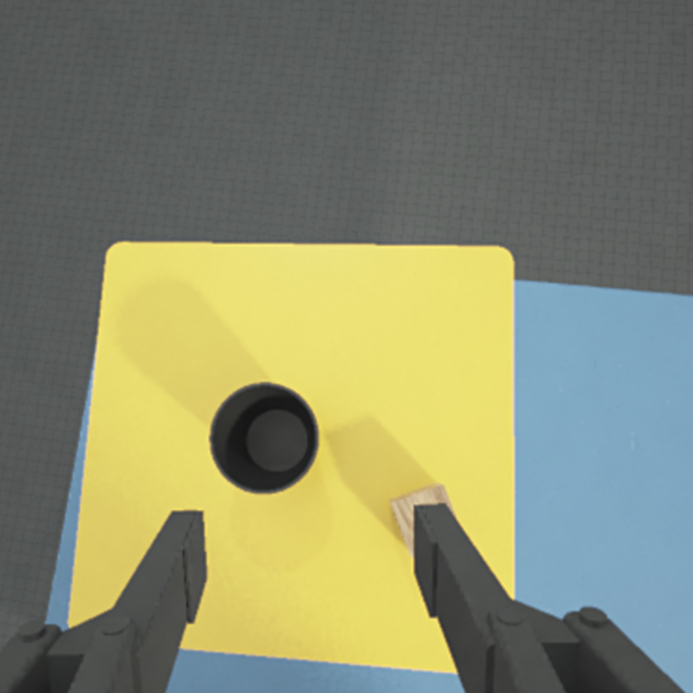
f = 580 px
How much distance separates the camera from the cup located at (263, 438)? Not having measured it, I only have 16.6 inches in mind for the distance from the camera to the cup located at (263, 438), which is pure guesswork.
20.7 inches
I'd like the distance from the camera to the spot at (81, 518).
20.4 inches
